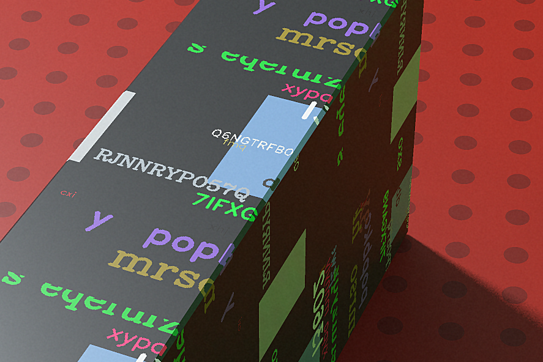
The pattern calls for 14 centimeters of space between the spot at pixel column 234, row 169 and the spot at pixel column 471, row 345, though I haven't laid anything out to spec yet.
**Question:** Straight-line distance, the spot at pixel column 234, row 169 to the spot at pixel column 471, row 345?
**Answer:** 10.5 centimeters

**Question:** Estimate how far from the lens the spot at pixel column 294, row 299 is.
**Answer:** 34.5 centimeters

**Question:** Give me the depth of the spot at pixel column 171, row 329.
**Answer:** 28.4 centimeters

